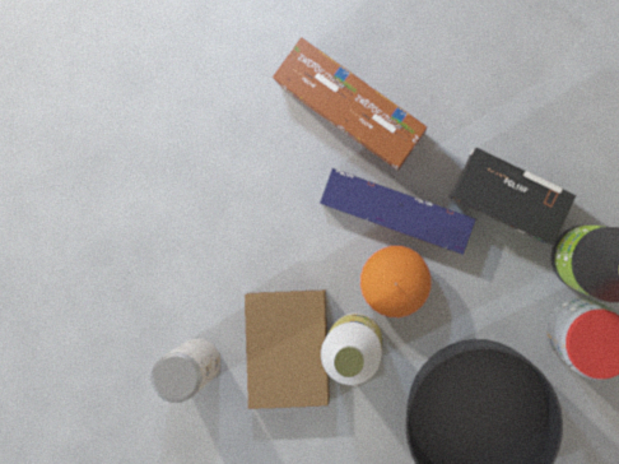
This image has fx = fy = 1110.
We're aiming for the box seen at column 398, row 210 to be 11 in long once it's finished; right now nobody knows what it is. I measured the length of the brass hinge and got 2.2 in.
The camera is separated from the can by 45.5 in.
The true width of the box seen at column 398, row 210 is 1.7 in.
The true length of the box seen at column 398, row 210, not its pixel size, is 6.8 in.
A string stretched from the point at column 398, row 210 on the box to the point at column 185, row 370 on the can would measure 11.6 in.
